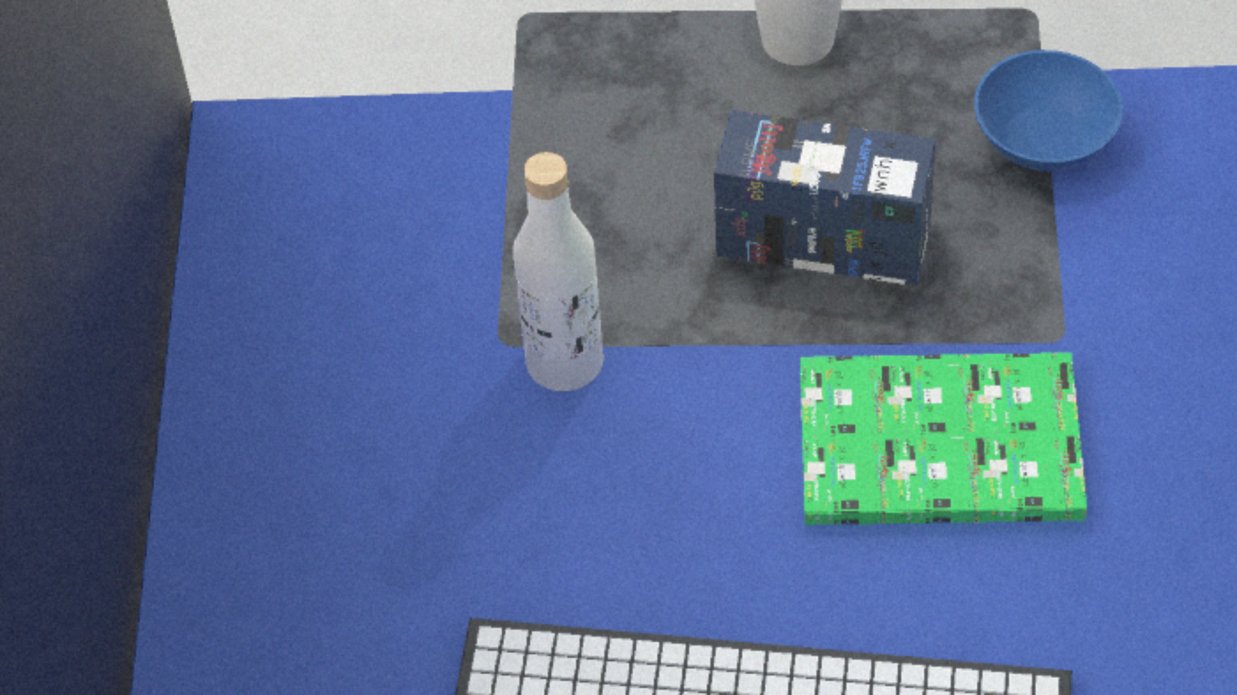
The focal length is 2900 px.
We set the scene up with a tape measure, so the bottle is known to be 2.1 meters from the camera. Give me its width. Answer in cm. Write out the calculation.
Depth = 210.0 cm, as given
Edge pixels: (517, 275), (594, 267)
Apparent size = sqrt((594 - 517)^2 + (275 - 267)^2) = 77 px
Real size = depth * apparent size / focal length = 210.0 * 77 / 2900 = 5.6 cm
